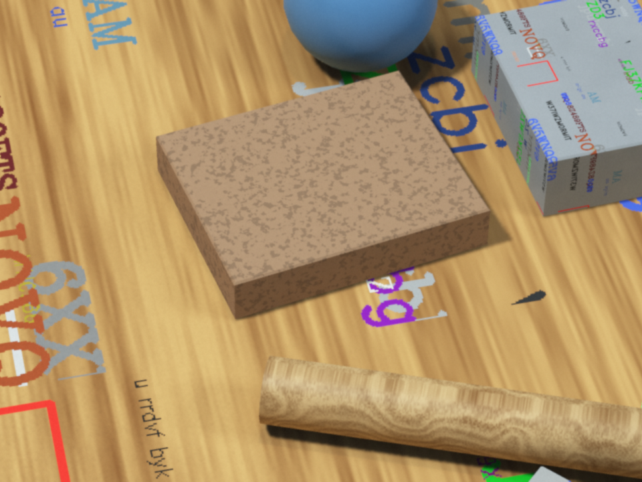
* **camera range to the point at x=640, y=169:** 35 inches
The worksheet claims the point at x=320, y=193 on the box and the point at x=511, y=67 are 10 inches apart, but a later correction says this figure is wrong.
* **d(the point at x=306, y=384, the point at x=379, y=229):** 3 inches
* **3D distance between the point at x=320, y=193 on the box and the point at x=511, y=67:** 4 inches
